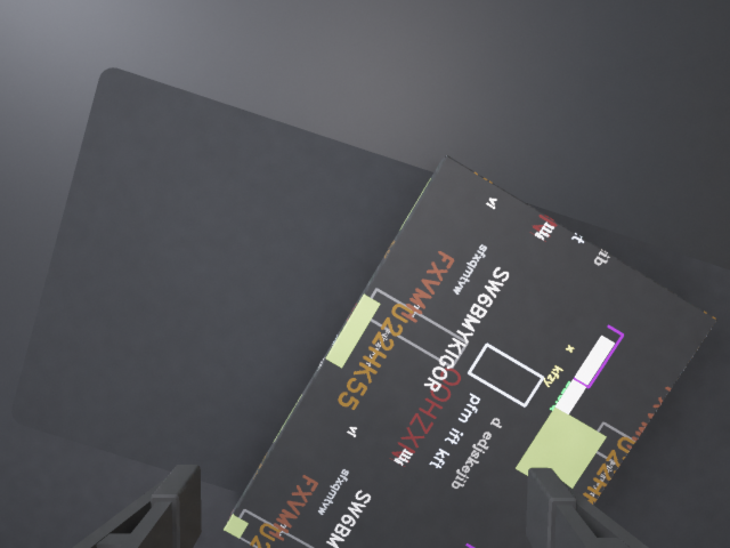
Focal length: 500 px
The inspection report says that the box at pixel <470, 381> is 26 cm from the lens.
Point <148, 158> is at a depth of 27 cm.
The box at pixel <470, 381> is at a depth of 26 cm.
